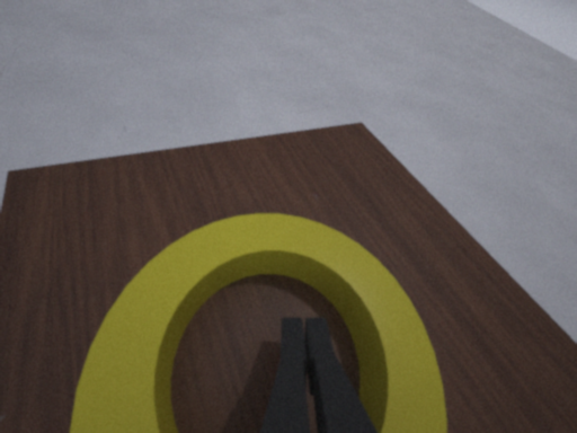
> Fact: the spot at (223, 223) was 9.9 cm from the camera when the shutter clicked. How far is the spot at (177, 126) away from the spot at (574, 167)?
33.3 cm
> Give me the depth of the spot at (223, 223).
9.9 cm
